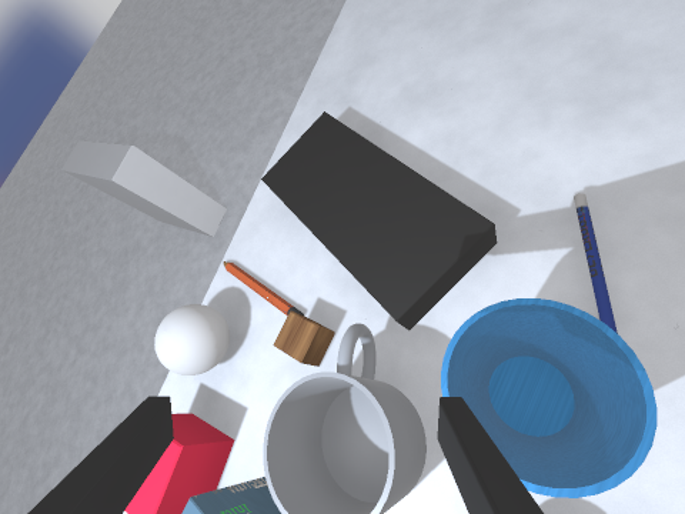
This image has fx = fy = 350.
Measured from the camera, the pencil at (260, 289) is 34.9 centimeters away.
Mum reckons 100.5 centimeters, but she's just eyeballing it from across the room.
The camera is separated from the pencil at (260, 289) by 34.9 centimeters.
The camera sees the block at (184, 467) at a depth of 26.6 centimeters.
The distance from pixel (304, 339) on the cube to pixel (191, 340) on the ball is 10.3 centimeters.
